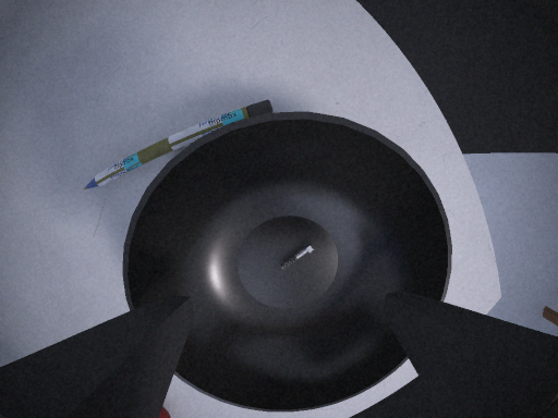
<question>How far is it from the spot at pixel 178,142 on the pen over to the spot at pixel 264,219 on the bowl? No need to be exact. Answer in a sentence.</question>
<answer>The vector from the spot at pixel 178,142 on the pen to the spot at pixel 264,219 on the bowl has a length of 0.07 m.</answer>
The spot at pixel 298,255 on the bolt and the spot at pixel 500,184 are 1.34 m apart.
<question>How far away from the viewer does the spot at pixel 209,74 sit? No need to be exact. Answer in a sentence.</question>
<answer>The distance between the lens and the spot at pixel 209,74 is 0.13 m.</answer>
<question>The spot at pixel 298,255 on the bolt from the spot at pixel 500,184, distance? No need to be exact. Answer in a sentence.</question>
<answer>A string stretched from the spot at pixel 298,255 on the bolt to the spot at pixel 500,184 would measure 1.34 m.</answer>
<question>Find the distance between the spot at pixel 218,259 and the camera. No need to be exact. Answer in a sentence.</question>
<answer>The spot at pixel 218,259 has a depth from the camera of 0.14 m.</answer>
